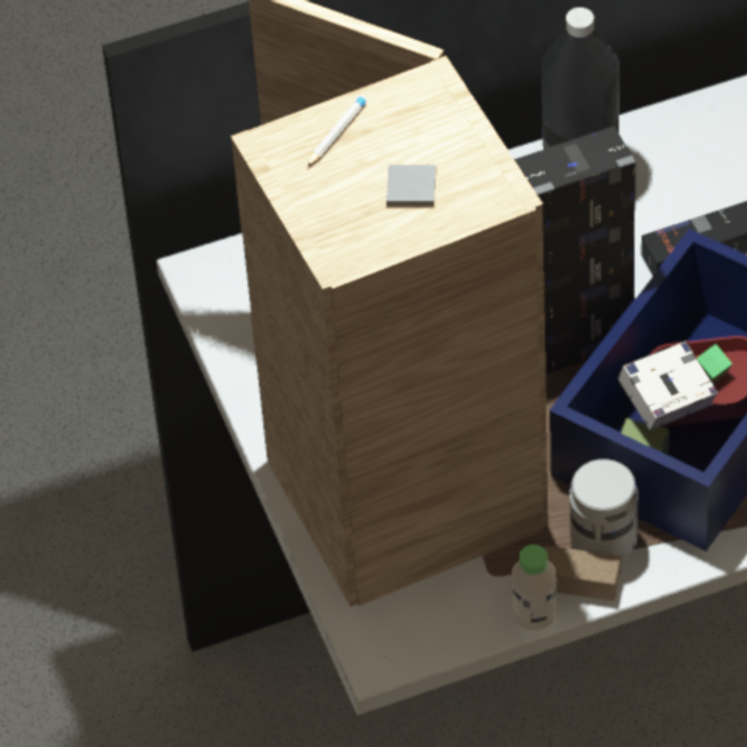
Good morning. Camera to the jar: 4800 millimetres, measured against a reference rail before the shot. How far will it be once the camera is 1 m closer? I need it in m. 3.8 m
